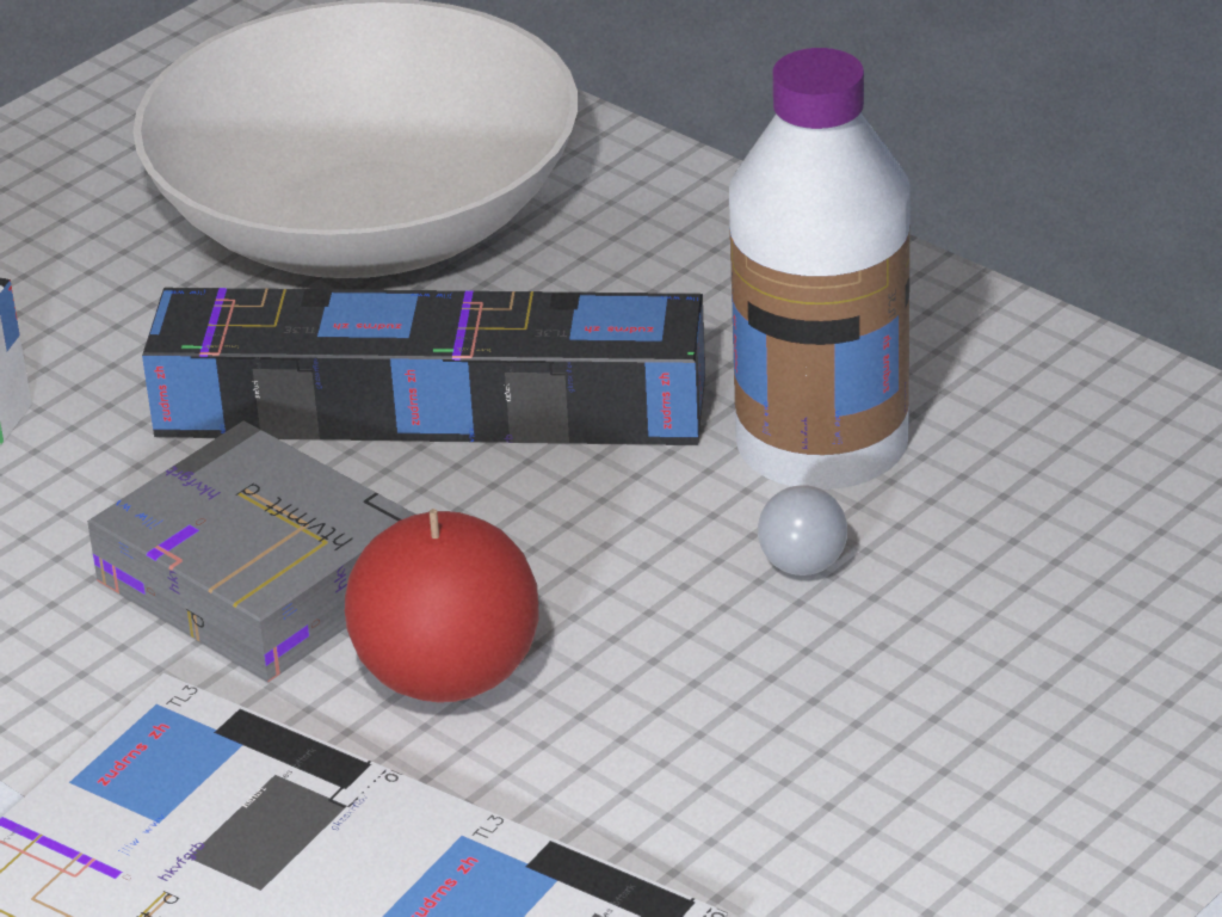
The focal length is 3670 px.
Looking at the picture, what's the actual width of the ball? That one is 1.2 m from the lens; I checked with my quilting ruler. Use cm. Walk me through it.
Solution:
Depth ≈ 120.0 cm (given)
Edge pixels: (758, 530), (846, 530)
Size in the image = 846 - 758 = 88 px
Actual size = depth · size in the image / focal length = 120.0 · 88 / 3670 = 2.9 cm
